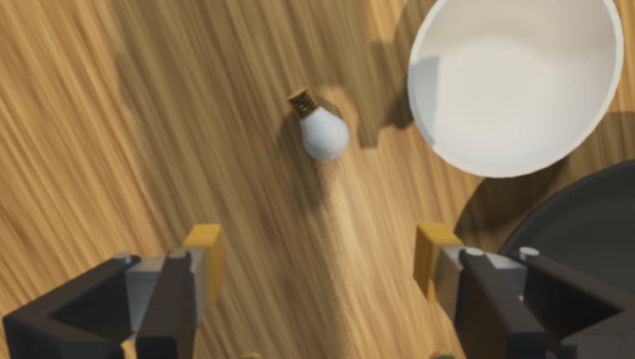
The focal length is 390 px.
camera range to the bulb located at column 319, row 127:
178 mm
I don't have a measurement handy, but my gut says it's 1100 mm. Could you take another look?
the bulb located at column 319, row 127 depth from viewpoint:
178 mm
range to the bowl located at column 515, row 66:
194 mm
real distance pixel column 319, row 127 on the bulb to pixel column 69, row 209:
138 mm
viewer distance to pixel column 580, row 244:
226 mm
